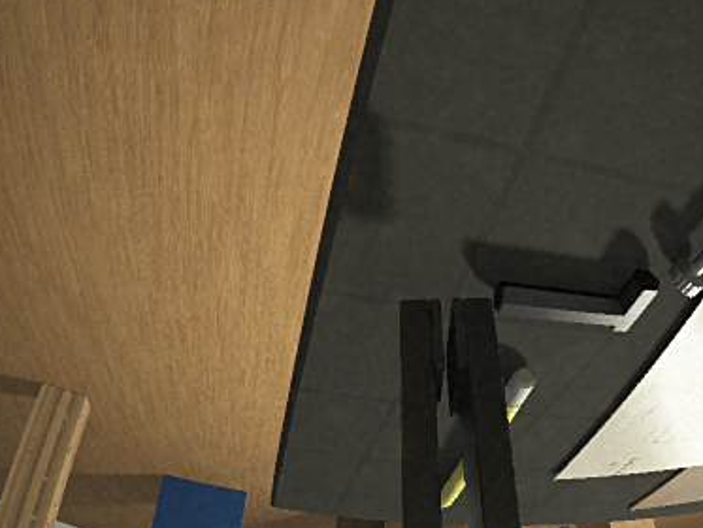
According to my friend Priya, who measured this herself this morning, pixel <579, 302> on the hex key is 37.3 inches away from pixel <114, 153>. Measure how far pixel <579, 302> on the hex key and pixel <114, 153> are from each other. 37.3 inches
